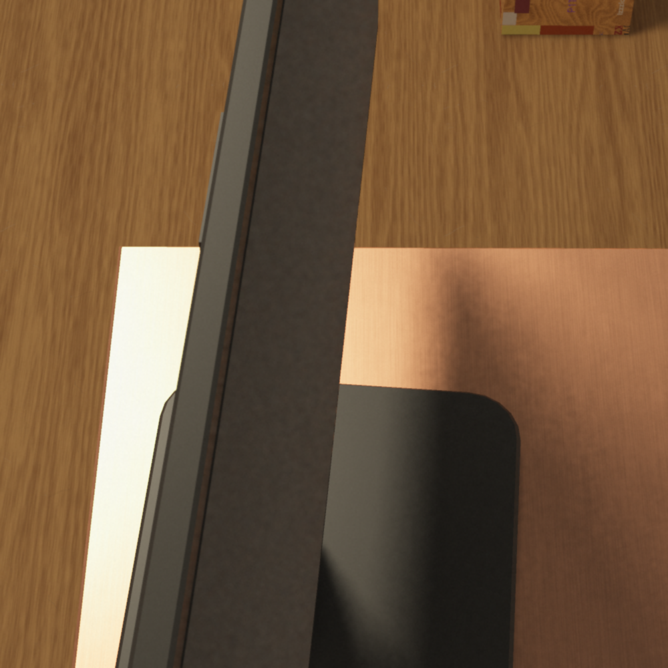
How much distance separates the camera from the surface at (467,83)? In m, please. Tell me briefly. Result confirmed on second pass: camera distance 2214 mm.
Using the given value, 2.214 m.
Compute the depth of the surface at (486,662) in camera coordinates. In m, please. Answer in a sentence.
It's 0.762 m away.
